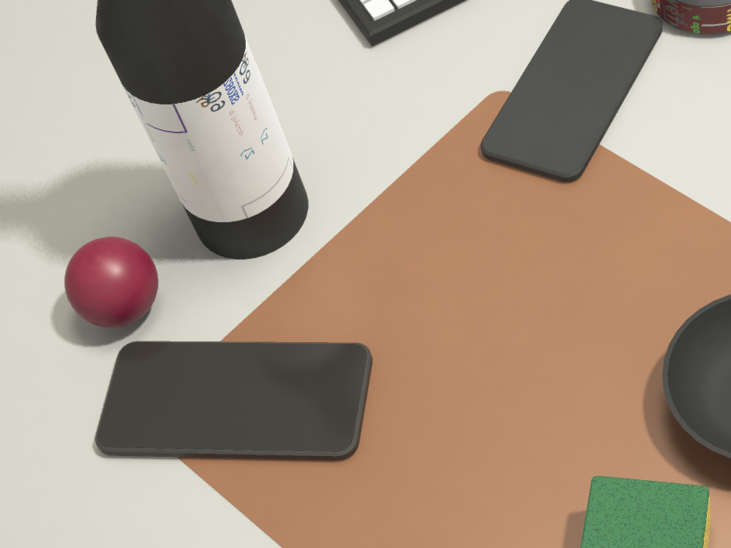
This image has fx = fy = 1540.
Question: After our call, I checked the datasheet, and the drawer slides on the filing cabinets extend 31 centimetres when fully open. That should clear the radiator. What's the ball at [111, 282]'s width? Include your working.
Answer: Depth ≈ 94.3 cm
Edges: (64, 282), (157, 282)
Size in the image = 157 − 64 = 93 px
Physical size = depth × size in the image / focal length = 94.3 × 93 / 1540 = 5.7 cm
